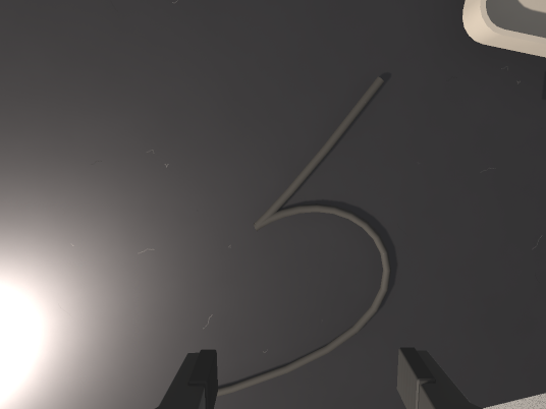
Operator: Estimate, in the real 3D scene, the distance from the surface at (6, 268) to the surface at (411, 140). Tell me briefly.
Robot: A string stretched from the surface at (6, 268) to the surface at (411, 140) would measure 29.7 cm.
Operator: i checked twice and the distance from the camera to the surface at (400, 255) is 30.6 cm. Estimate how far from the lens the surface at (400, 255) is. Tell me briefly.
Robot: The surface at (400, 255) sits 30.6 cm from the camera.
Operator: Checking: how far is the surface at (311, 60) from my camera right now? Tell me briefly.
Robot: The range from the camera to the surface at (311, 60) is 28.7 cm.
